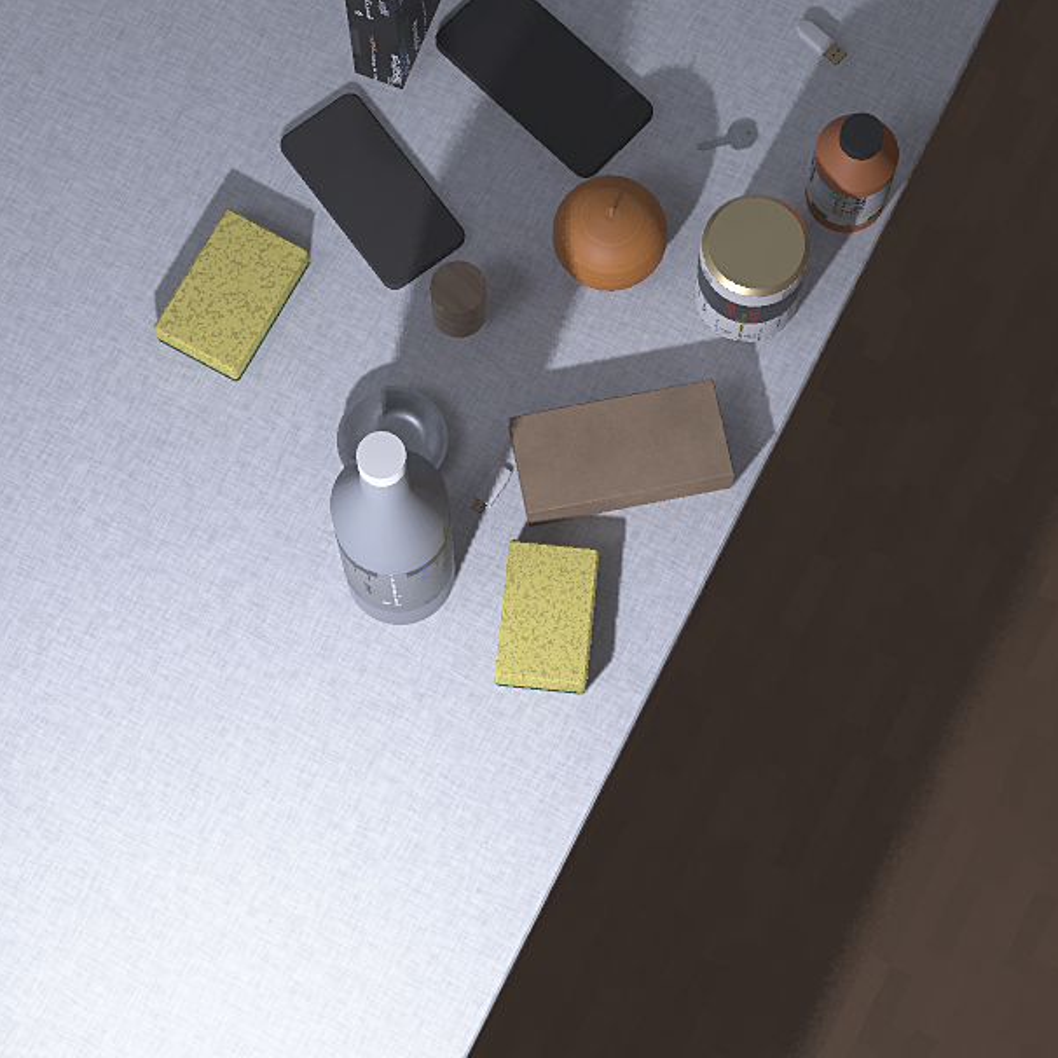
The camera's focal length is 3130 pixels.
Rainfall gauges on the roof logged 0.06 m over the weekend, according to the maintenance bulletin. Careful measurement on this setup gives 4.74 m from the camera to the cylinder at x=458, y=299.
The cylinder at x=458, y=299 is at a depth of 4.74 m.
